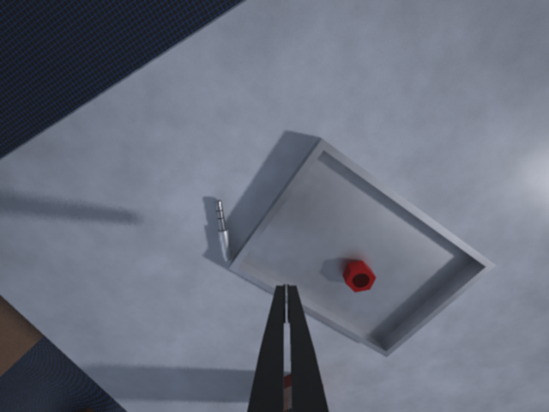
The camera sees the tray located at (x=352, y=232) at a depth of 232 millimetres.
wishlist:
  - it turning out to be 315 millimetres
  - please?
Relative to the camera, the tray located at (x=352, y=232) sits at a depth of 232 millimetres.
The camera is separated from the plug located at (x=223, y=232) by 228 millimetres.
